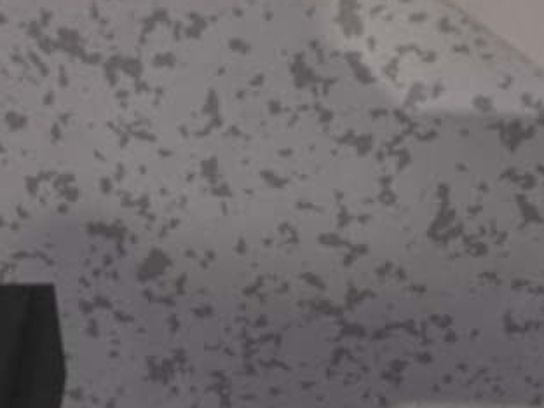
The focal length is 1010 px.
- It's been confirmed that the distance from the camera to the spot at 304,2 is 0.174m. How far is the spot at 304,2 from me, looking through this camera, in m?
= 0.174
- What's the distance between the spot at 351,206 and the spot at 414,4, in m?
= 0.039
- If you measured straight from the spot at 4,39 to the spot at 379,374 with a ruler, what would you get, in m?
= 0.098
